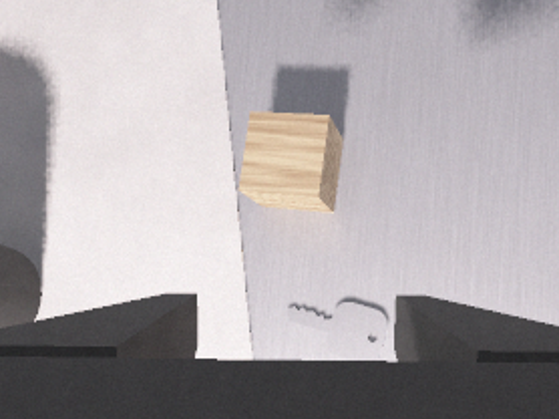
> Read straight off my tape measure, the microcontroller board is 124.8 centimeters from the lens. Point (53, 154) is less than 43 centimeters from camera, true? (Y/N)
Y.
